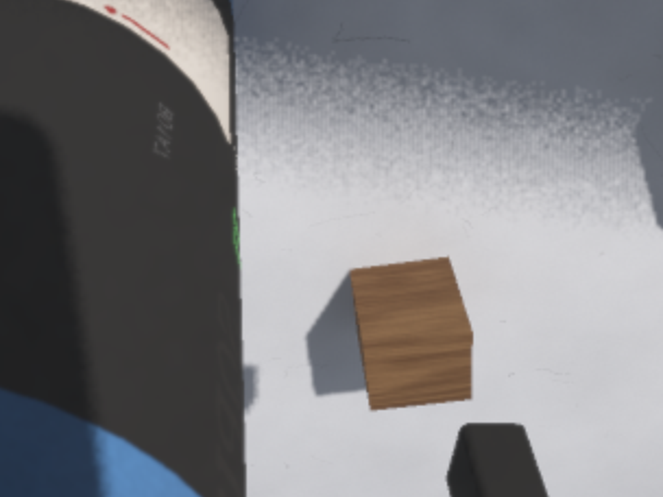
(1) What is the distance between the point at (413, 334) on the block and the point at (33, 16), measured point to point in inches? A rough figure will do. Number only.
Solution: 5
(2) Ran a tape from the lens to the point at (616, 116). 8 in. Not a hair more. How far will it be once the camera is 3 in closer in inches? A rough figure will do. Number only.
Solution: 5
